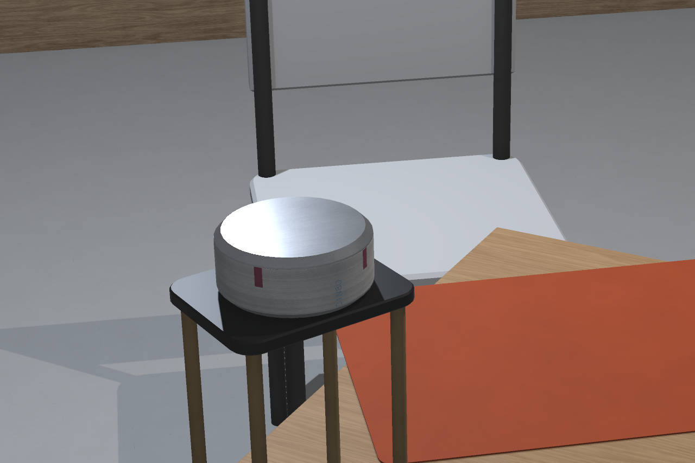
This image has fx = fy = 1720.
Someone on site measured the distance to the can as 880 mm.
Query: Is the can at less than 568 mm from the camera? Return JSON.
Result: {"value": false}
